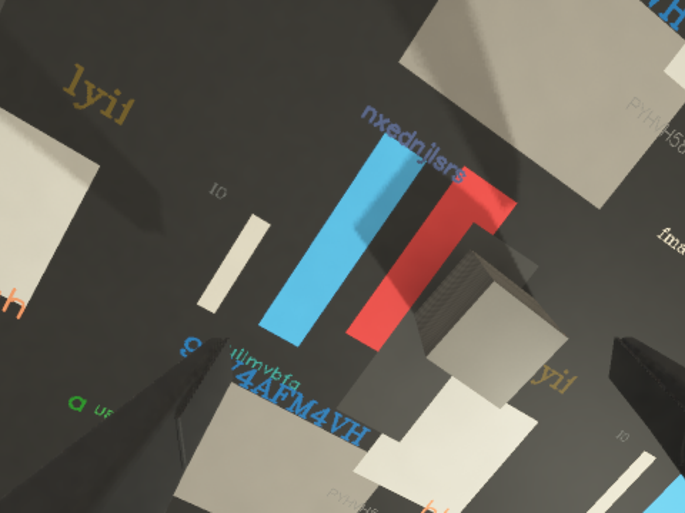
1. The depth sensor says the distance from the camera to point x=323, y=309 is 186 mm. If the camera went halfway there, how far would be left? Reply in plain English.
That comes to 93 mm.
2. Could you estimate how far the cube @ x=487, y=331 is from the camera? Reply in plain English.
The range from the camera to the cube @ x=487, y=331 is 154 mm.
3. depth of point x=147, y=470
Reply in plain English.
The scene depth at point x=147, y=470 is 104 mm.
